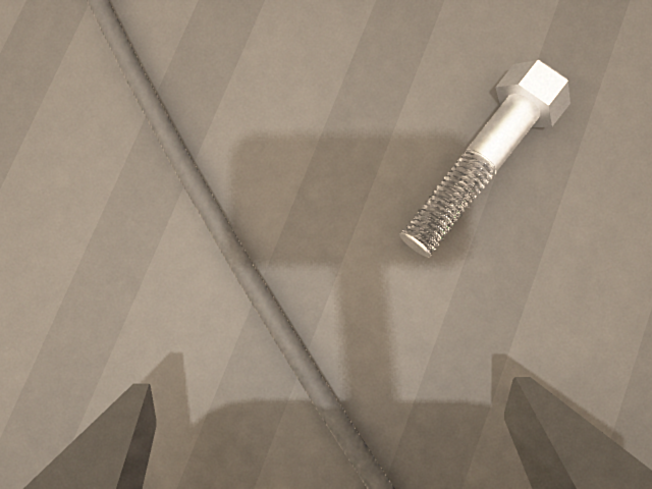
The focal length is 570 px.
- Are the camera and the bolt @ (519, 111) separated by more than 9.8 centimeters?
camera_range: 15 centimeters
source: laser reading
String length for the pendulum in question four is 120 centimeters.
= yes
